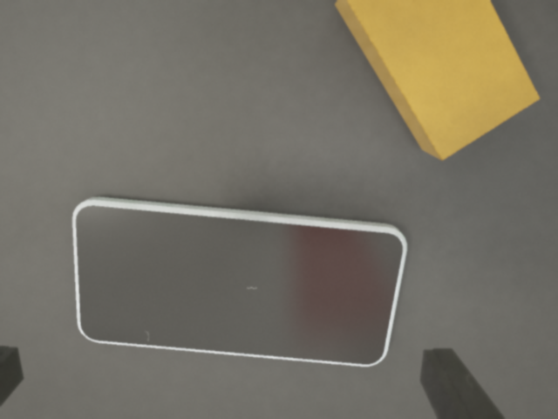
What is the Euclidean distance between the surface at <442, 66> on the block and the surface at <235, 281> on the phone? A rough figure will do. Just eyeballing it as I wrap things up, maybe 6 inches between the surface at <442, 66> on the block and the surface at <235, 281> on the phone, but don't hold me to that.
5 inches
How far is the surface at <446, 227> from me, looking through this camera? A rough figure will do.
8 inches
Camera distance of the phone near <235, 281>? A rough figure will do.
8 inches
